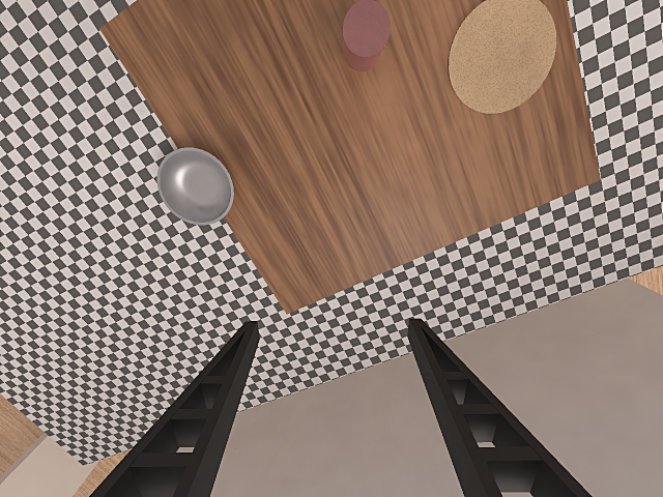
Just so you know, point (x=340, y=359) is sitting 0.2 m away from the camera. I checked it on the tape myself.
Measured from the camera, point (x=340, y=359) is 0.2 m away.
